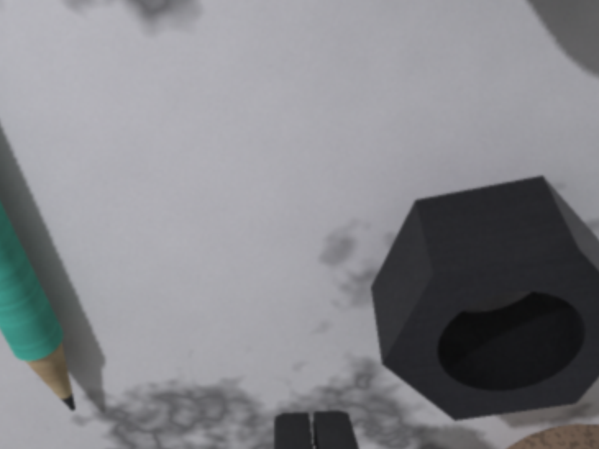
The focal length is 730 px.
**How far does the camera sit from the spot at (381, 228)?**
13.7 cm

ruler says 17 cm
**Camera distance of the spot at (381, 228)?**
17 cm

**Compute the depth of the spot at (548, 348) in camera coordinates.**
16.9 cm

